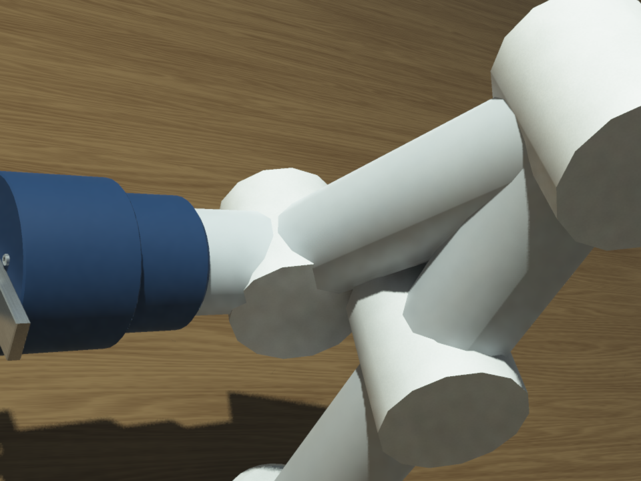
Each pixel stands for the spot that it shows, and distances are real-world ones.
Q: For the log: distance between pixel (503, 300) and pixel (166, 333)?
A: 0.334 metres
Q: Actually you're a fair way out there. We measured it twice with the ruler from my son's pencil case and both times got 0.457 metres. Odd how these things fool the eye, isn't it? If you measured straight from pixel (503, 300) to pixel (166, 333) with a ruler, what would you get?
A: 0.457 metres
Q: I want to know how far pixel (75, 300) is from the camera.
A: 0.523 metres
